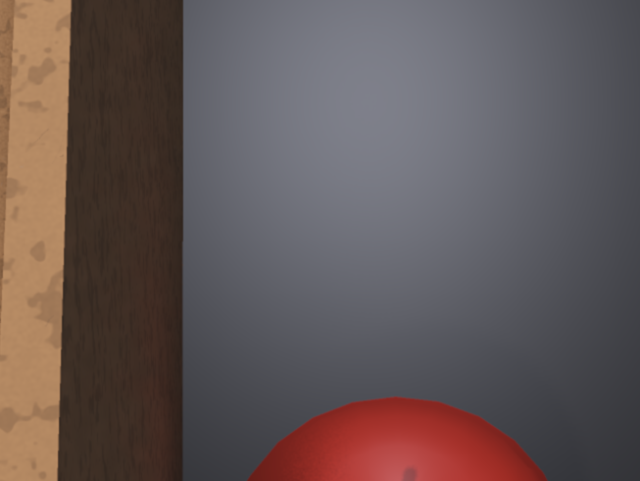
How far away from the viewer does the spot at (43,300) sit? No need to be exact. 11 in
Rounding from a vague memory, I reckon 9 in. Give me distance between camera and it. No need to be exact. 11 in
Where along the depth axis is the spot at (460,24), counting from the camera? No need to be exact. 22 in
